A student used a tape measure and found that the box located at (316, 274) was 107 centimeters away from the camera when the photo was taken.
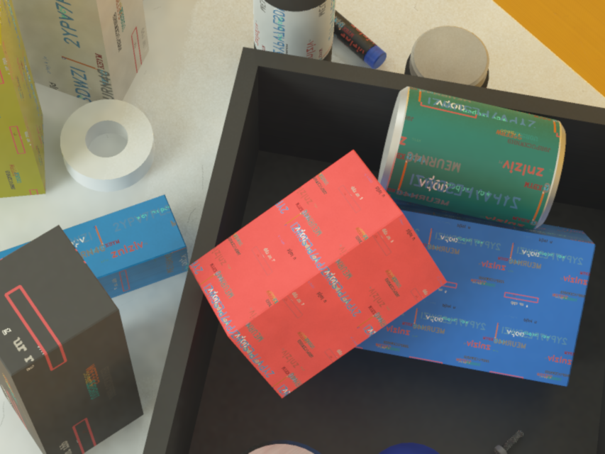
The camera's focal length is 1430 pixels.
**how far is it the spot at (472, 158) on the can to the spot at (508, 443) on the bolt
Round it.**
Taking depth into account, the spot at (472, 158) on the can and the spot at (508, 443) on the bolt are 26 centimeters apart.

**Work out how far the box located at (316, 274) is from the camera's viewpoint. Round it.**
Seen from the camera, the box located at (316, 274) lies at a depth of 107 centimeters.

